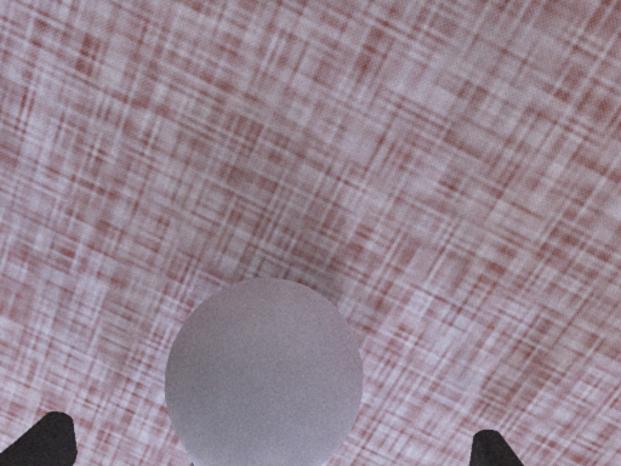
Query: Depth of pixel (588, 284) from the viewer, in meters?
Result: 0.096 metres.
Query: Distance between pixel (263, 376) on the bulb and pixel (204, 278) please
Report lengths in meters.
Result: 0.04 metres.
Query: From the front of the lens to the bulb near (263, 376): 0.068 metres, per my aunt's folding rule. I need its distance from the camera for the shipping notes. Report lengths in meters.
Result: 0.068 metres.
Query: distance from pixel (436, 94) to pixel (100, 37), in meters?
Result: 0.07 metres.
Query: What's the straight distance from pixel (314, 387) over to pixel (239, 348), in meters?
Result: 0.014 metres.
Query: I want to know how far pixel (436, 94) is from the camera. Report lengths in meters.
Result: 0.088 metres.
